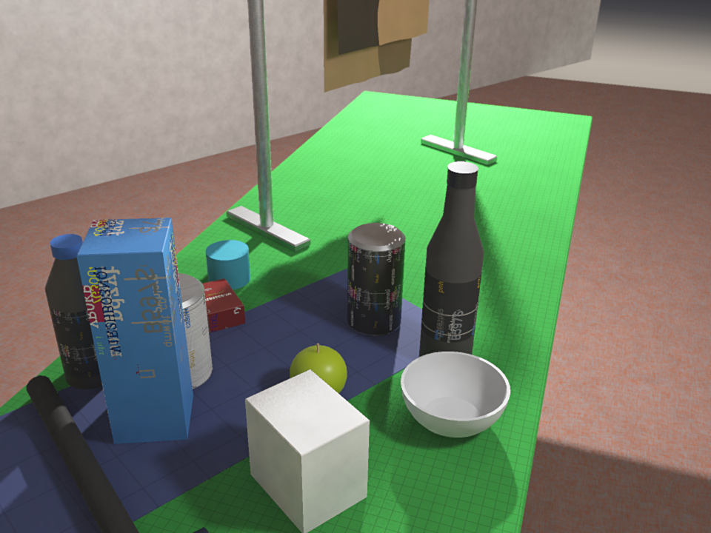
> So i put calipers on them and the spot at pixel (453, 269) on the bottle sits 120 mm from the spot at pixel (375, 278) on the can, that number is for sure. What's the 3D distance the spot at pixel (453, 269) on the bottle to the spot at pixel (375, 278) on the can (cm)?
12 cm.
